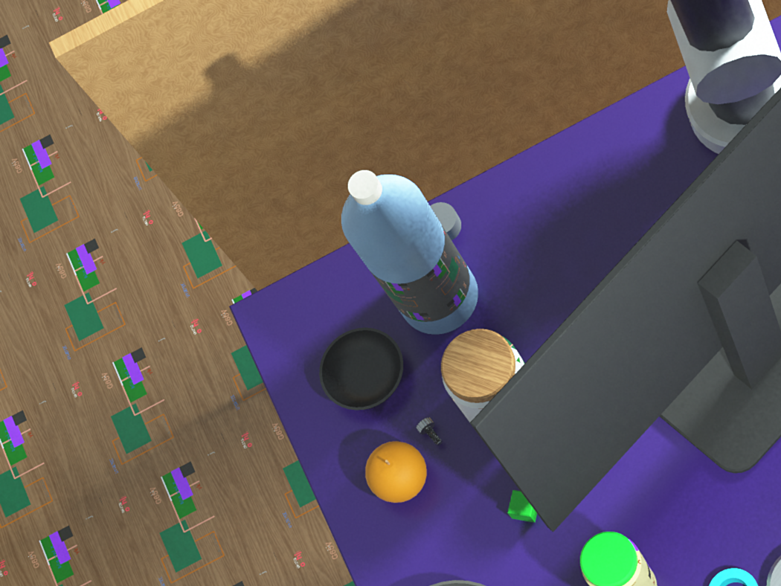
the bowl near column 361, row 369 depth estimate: 263 centimeters.
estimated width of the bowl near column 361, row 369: 9 centimeters.
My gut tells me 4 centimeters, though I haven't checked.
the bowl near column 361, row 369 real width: 9 centimeters.
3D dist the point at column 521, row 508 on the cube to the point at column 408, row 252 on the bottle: 30 centimeters.
